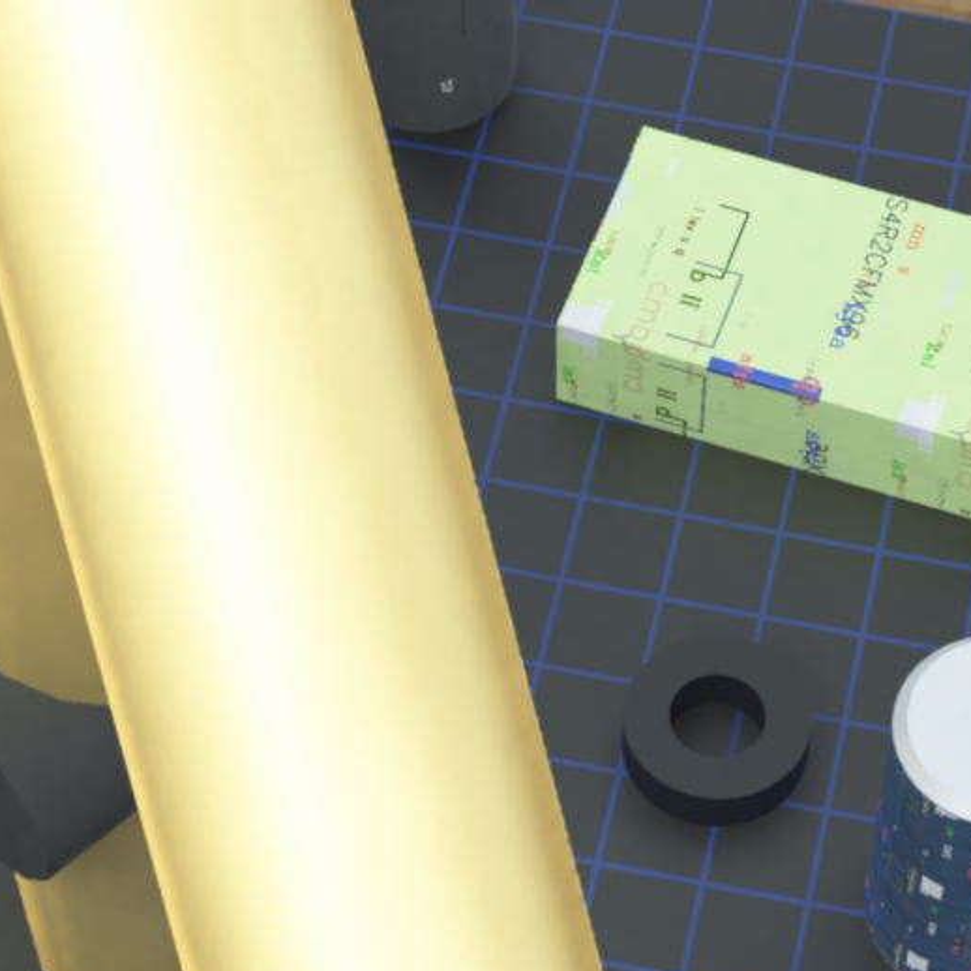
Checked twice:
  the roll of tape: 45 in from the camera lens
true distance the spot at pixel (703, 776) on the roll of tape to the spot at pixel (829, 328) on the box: 6.7 in
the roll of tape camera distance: 45 in
